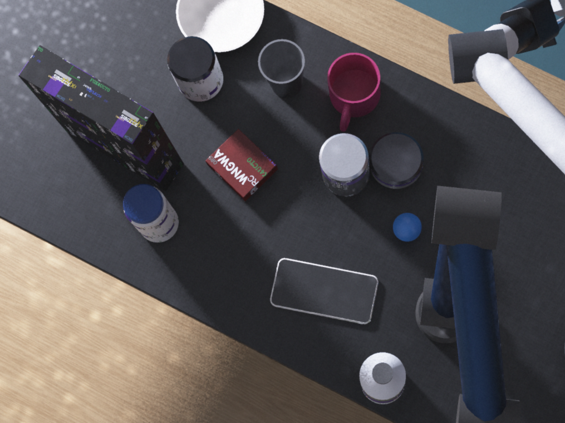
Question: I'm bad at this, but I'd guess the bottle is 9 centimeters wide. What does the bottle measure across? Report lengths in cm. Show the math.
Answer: Distance from the camera: about 193.2 cm
Edges: (359, 378), (405, 378)
Span in pixels = 405 - 359 = 46 px
Focal length: about 1340 px
Actual span = distance from the camera * span in pixels / focal length = 193.2 * 46 / 1340 = 6.6 cm
